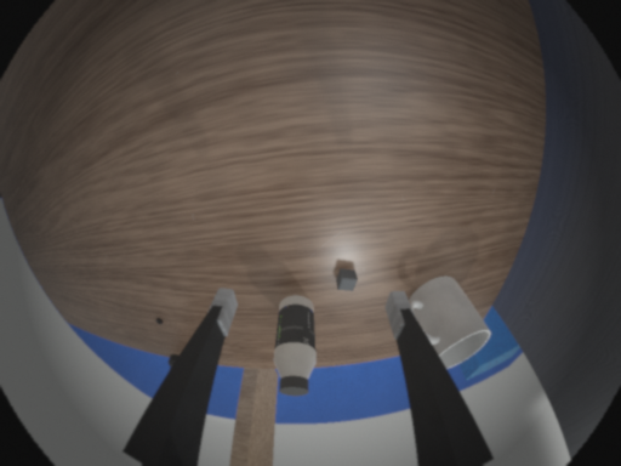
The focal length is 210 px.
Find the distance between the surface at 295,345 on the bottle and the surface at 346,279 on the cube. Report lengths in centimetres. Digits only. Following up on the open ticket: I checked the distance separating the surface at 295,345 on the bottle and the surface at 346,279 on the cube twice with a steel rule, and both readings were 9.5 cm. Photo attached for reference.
9.5

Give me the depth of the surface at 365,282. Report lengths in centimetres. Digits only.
27.3

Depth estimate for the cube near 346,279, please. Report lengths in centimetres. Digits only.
24.4

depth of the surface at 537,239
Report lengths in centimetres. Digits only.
28.6

